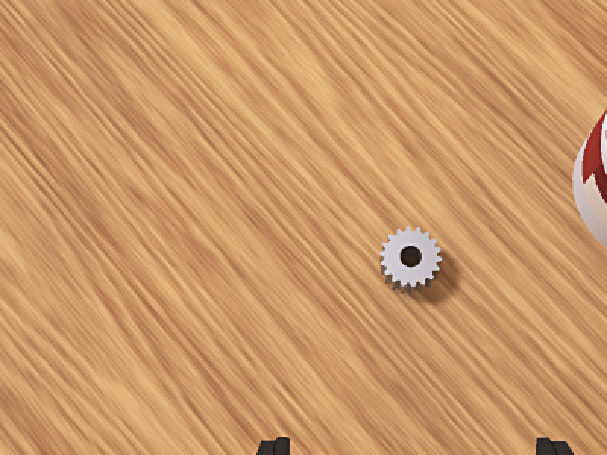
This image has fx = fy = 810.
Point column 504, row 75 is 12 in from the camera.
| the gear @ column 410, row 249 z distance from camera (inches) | 11.1 |
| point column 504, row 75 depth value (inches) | 12 |
